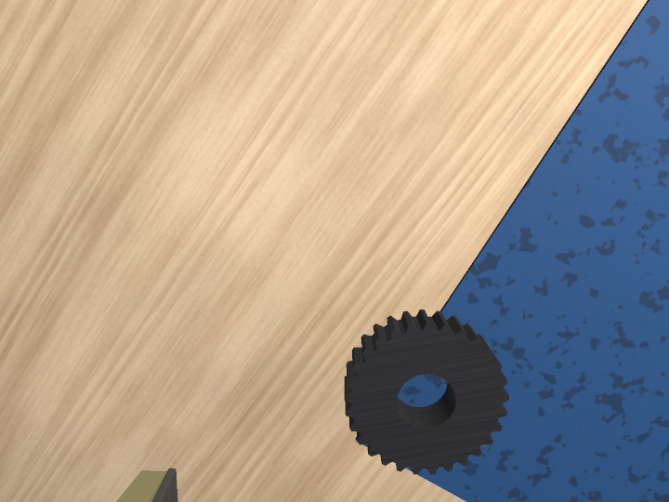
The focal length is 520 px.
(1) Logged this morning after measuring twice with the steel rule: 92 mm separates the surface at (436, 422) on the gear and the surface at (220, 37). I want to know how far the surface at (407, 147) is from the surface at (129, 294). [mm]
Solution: 69
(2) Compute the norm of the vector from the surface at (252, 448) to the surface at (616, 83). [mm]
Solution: 113
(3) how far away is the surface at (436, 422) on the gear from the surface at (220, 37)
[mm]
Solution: 92
